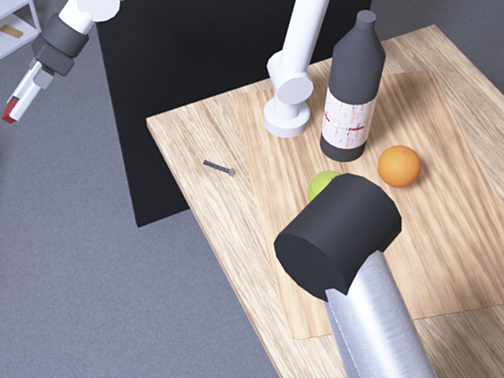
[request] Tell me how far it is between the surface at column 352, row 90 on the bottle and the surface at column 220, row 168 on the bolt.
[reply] 11.4 inches
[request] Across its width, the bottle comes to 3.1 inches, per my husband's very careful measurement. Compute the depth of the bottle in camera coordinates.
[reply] 42.7 inches
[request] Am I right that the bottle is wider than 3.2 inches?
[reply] no
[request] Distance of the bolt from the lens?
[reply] 47.3 inches
